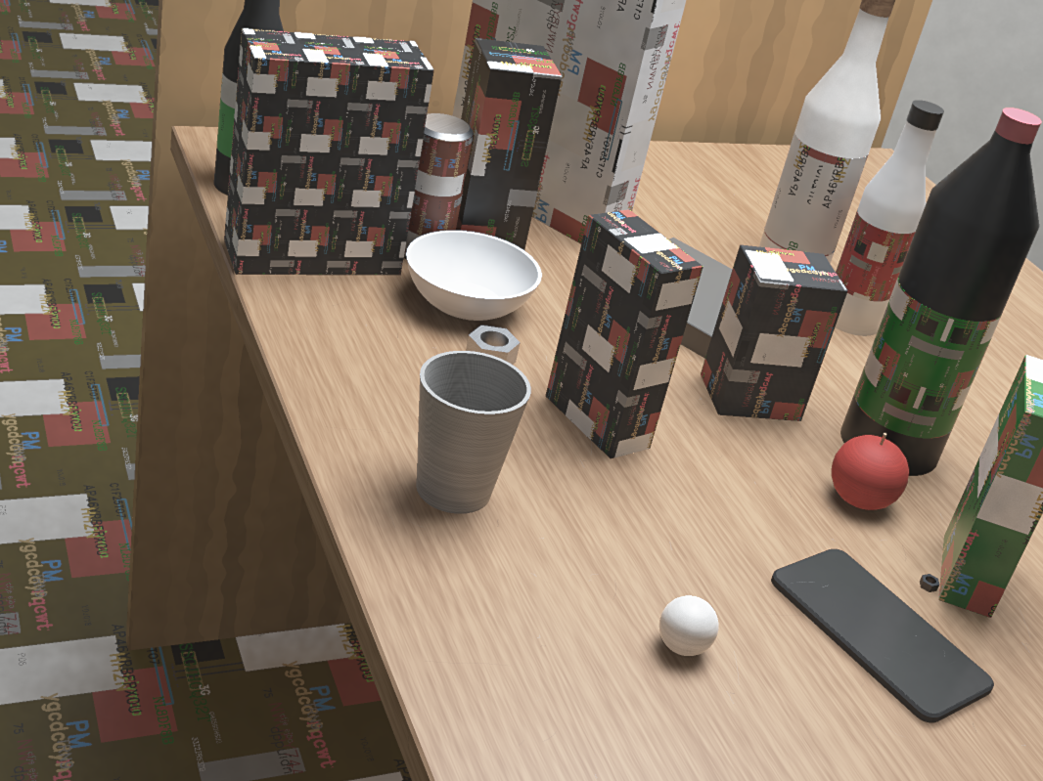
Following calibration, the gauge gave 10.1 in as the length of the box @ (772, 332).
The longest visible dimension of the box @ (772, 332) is 10.1 in.
